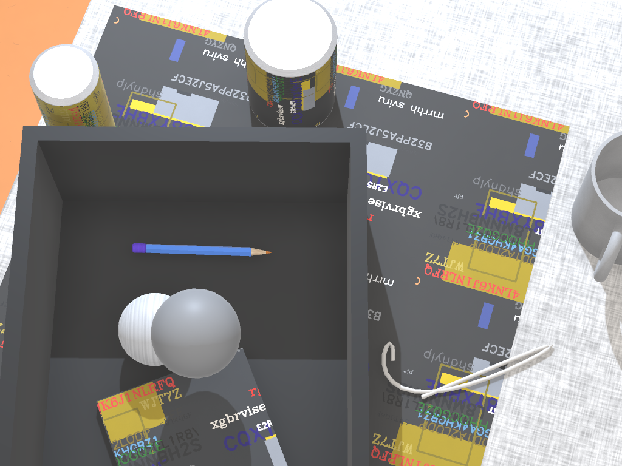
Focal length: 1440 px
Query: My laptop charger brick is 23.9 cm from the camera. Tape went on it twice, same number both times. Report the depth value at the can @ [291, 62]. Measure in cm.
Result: Approximately 111.9 cm
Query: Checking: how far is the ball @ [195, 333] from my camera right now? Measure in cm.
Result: Approximately 103.8 cm
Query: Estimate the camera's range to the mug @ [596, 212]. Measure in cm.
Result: Approximately 111.7 cm
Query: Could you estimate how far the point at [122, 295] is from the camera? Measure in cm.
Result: Approximately 116.1 cm
